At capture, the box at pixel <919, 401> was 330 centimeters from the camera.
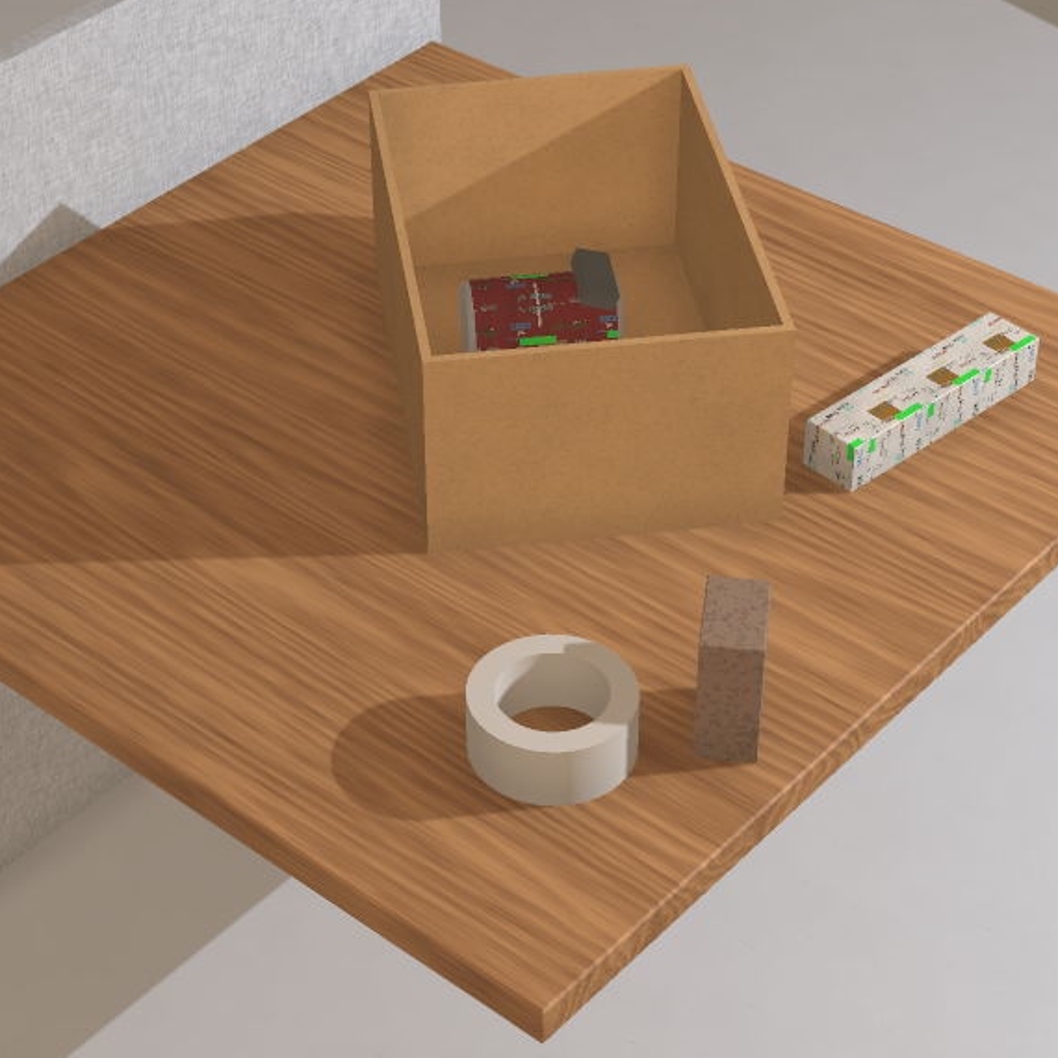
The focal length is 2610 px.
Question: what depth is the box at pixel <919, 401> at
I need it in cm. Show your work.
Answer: Distance ≈ 330.0 cm, as given
No estimate is needed, so the answer is 330.0 cm.
